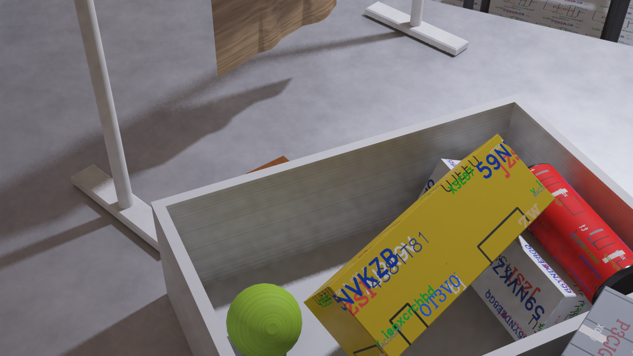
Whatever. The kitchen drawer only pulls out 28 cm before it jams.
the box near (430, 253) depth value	60 cm.
